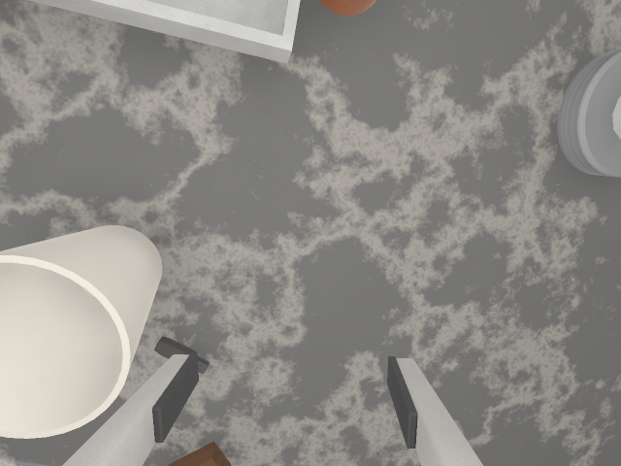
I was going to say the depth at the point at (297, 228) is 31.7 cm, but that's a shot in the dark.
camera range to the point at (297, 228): 25.2 cm
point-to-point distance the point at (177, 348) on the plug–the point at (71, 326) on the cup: 6.8 cm
